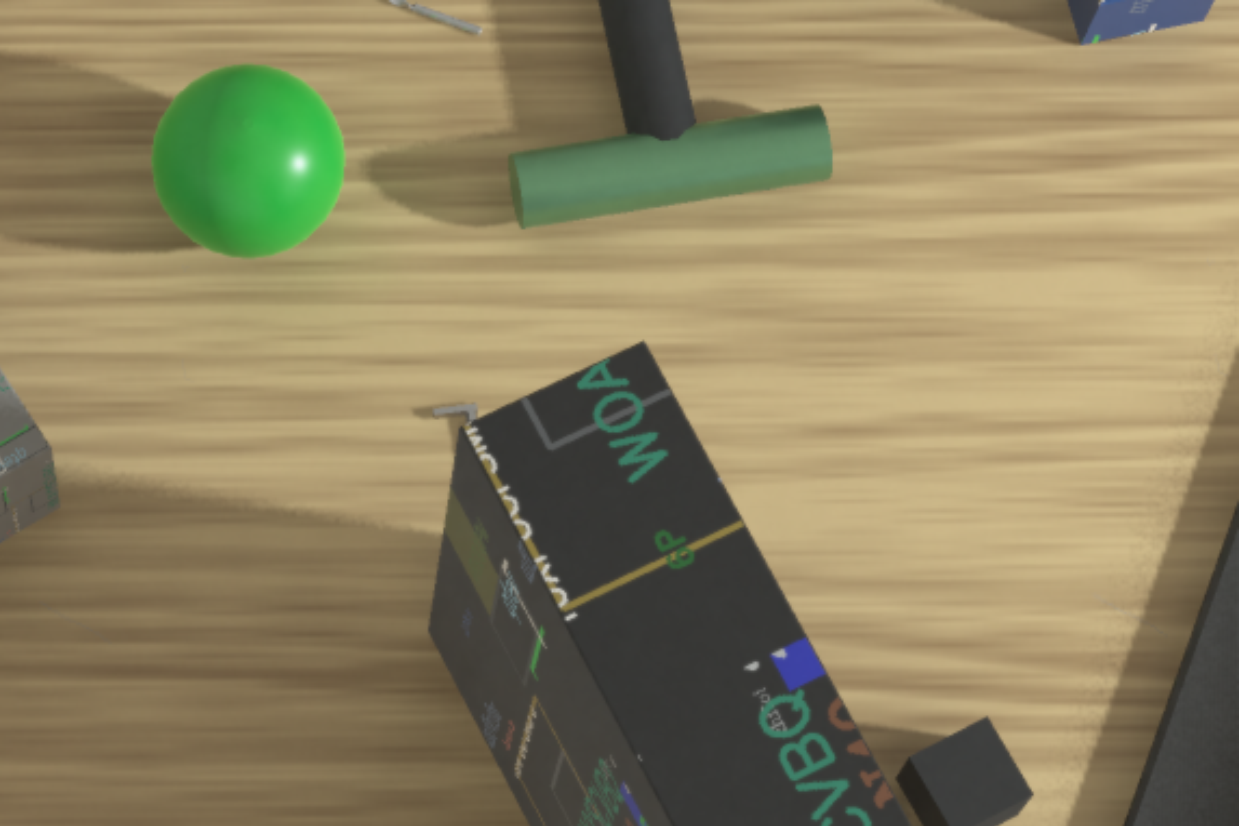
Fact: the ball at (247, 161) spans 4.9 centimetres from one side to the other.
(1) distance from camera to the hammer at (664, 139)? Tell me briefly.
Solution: 106.5 centimetres from the camera.
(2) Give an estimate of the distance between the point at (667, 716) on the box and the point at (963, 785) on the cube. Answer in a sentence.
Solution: I get 16.8 centimetres.
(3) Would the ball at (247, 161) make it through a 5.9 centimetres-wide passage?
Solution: yes
